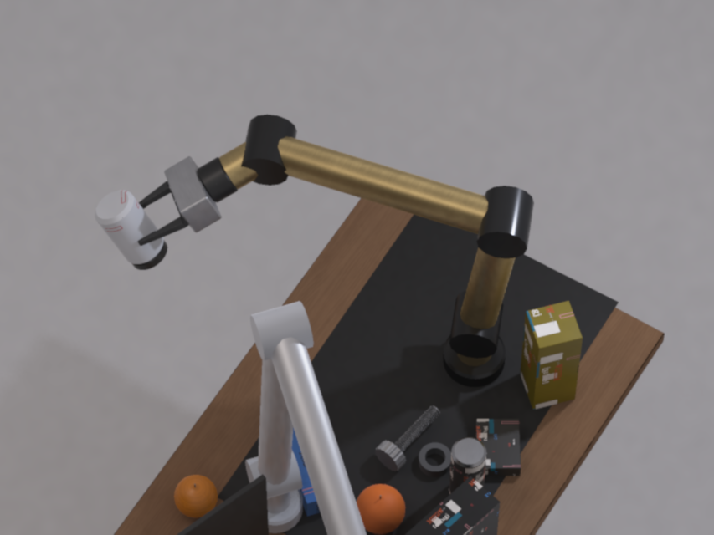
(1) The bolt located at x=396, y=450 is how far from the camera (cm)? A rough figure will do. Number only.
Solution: 511
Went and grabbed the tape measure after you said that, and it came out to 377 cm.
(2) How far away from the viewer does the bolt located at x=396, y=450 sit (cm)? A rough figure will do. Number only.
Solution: 377
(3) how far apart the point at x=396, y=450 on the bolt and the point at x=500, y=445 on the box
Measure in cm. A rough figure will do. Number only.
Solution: 12
